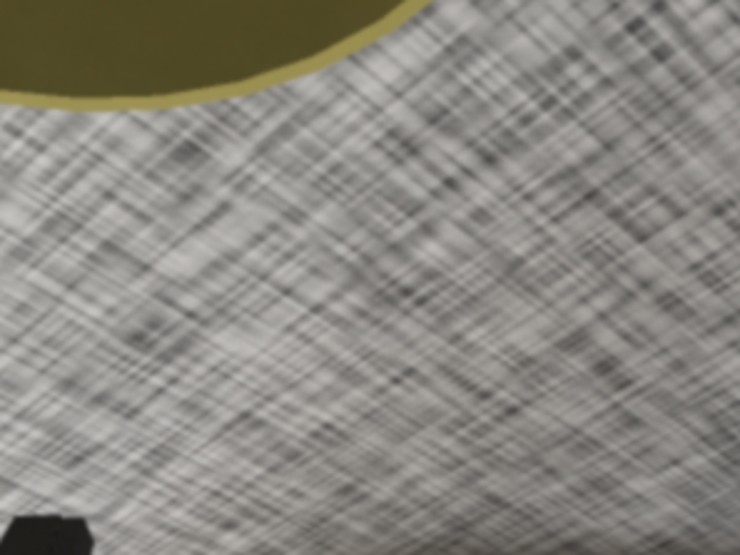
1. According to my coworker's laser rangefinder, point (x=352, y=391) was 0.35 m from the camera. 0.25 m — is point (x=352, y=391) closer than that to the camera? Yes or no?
No
